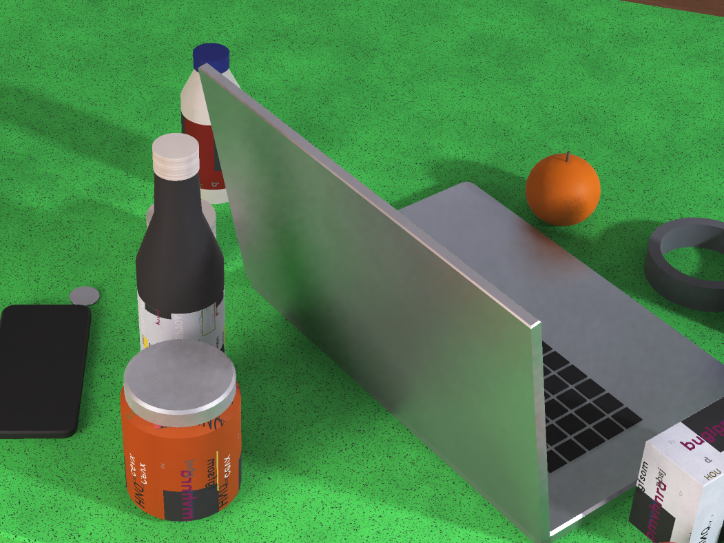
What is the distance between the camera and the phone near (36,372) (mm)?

Its depth is about 1151 mm.

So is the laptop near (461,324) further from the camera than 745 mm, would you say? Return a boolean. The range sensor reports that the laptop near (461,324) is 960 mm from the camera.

True

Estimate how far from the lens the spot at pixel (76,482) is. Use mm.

Depth: 1073 mm.

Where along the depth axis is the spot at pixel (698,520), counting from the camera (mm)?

1013 mm.

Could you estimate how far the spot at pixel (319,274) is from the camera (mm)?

It's 1111 mm away.

